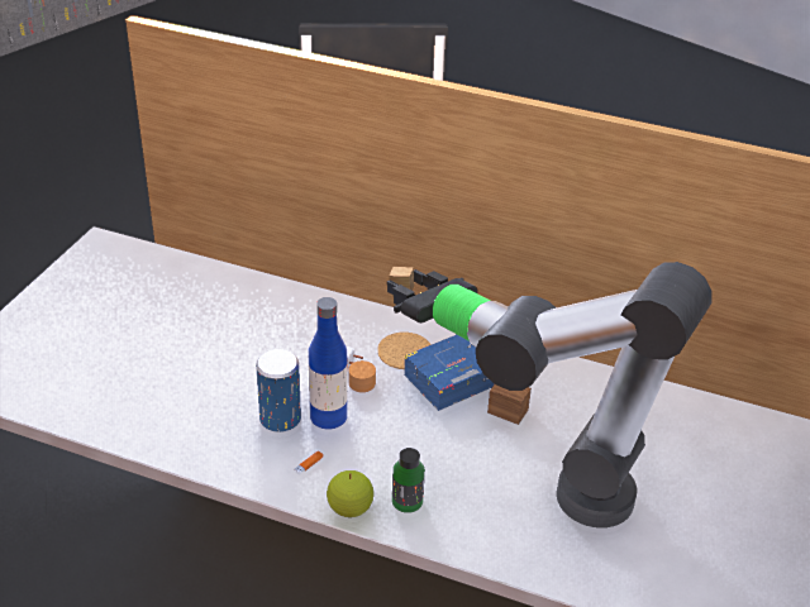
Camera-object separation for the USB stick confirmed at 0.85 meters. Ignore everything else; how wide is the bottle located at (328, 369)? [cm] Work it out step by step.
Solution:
Distance from the camera ≈ 171.2 cm
Endpoints: (309, 363), (346, 362)
Span in pixels = √((346 - 309)² + (363 - 362)²) = 37 px
Focal length ≈ 1130 px
True span = distance from the camera × span in pixels / focal length = 171.2 × 37 / 1130 = 5.6 cm
